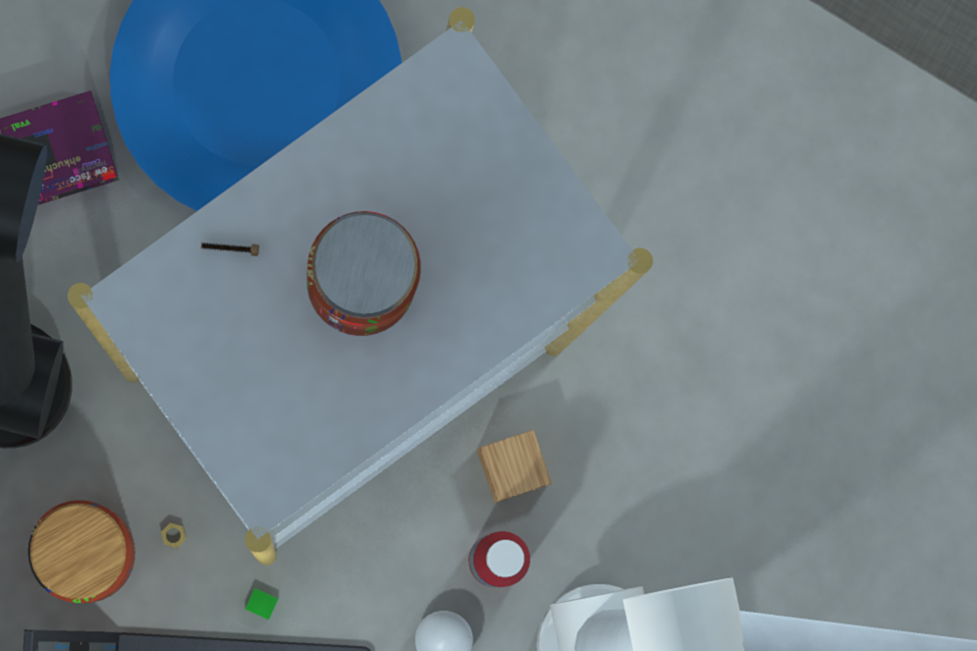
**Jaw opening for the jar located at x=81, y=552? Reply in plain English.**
For the jar located at x=81, y=552, the width is 0.09 m.

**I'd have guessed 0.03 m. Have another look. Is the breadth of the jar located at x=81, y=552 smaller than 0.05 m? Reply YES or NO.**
NO

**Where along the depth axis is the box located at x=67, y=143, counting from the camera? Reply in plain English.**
The camera depth at the box located at x=67, y=143 is 2.83 m.

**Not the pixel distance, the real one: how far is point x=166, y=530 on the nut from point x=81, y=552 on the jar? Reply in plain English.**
The vector from point x=166, y=530 on the nut to point x=81, y=552 on the jar has a length of 0.12 m.

